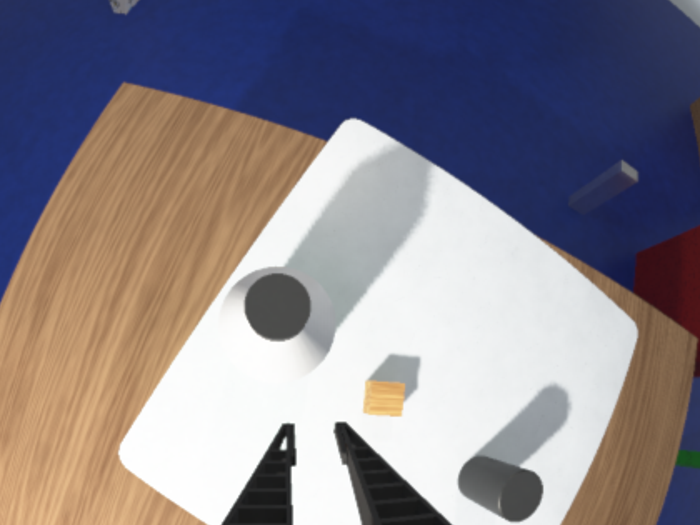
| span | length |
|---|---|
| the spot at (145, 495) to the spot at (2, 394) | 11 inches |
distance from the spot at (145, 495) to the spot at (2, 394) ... 11 inches
